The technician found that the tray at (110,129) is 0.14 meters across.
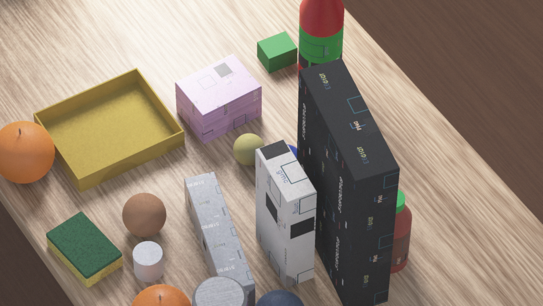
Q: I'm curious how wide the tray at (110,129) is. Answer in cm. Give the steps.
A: Actual size = 14.0 cm, as given
No estimate is needed, so the answer is 14.0 cm.
